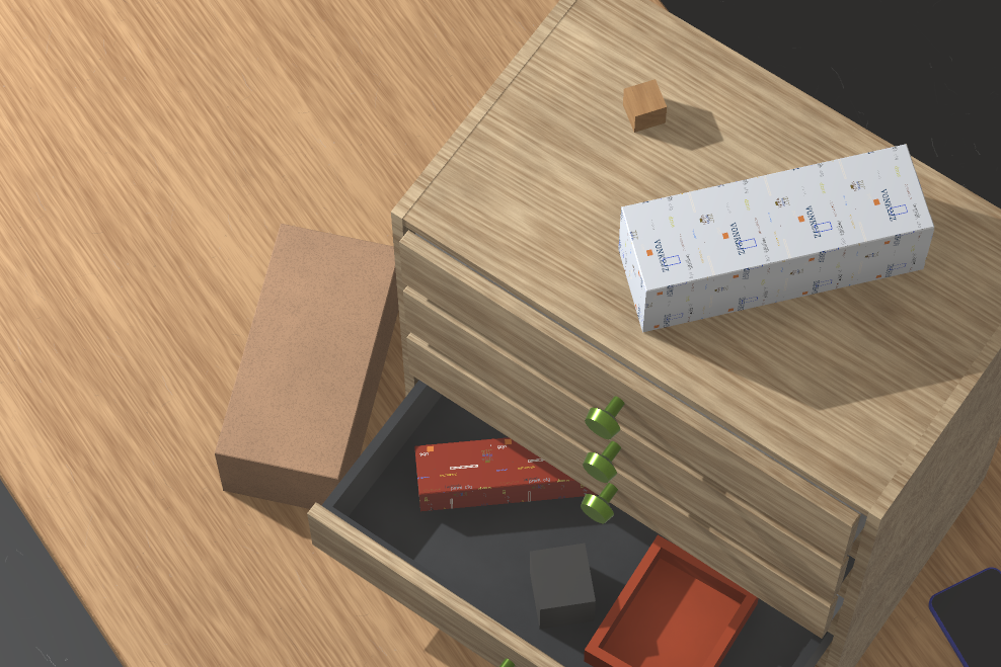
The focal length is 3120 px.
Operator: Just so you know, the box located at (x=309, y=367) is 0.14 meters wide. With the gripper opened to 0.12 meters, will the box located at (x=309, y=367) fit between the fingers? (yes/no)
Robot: no
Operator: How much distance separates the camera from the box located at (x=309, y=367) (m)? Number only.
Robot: 3.16
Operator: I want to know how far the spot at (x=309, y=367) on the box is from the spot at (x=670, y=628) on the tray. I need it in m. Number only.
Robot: 0.46
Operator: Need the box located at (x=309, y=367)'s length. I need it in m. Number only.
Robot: 0.28
